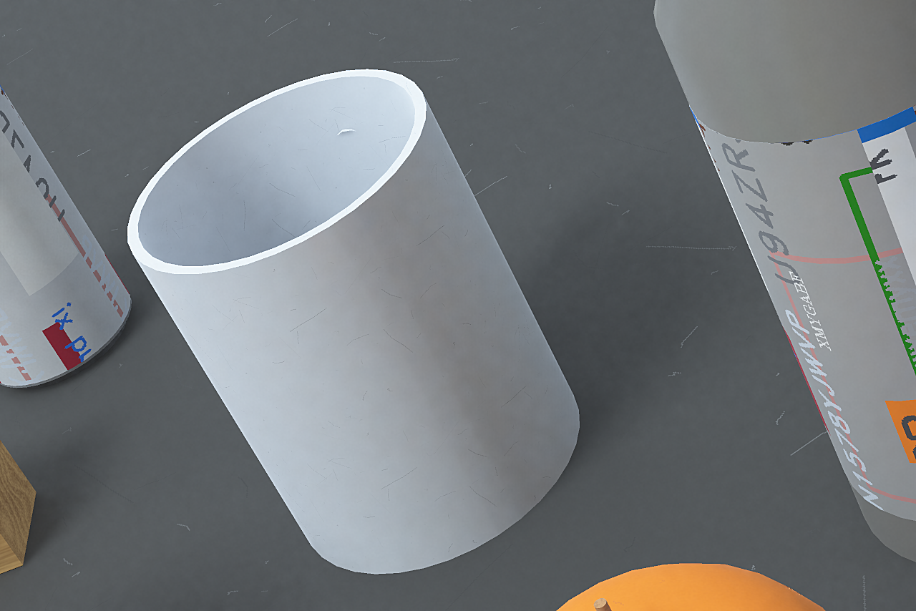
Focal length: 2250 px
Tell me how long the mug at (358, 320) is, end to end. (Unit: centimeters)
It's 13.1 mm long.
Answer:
That 13.1 mm doesn't fit this picture. I'd estimate 13.1 centimetres.
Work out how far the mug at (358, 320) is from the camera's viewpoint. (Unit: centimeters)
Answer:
around 53.9 centimetres
